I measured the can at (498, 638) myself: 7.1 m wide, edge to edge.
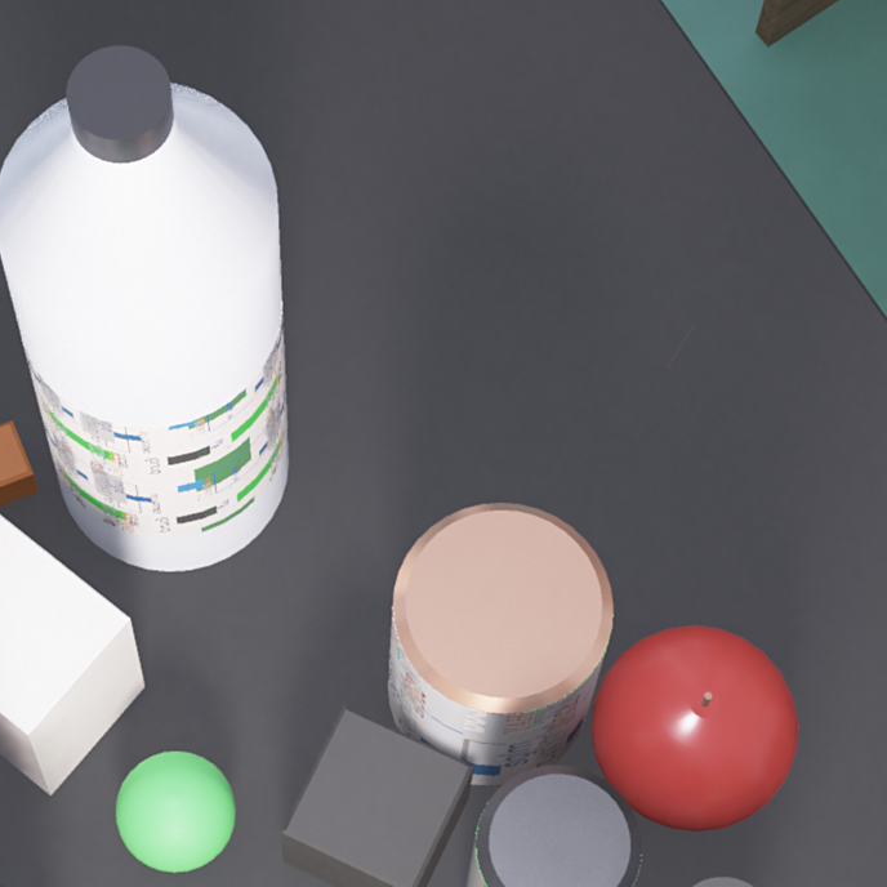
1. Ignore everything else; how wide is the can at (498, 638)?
About 7.1 cm, going by the photo. Is 7.1 m a typo?
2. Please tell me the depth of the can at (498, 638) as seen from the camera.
Estimated at 101.9 cm.
